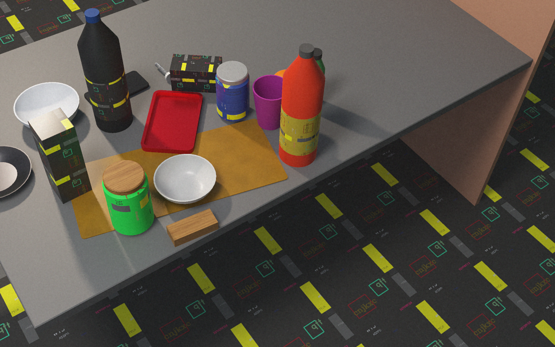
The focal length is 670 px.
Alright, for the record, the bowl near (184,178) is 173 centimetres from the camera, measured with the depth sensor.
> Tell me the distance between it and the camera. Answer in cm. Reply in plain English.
Seen from the camera, the bowl near (184,178) lies at a depth of 173 centimetres.
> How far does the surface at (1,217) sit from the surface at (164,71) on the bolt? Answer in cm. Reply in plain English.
From the surface at (164,71) on the bolt to the surface at (1,217) it is 63 centimetres.
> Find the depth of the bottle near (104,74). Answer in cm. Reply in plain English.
The bottle near (104,74) is at a depth of 168 centimetres.
